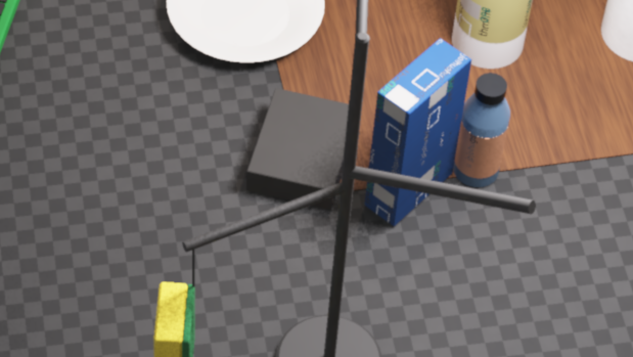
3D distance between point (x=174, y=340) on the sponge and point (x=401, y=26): 2.1 ft
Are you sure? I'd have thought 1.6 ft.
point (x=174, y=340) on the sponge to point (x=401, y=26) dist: 2.1 ft
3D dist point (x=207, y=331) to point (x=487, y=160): 1.1 ft
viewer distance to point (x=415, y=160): 6.3 ft
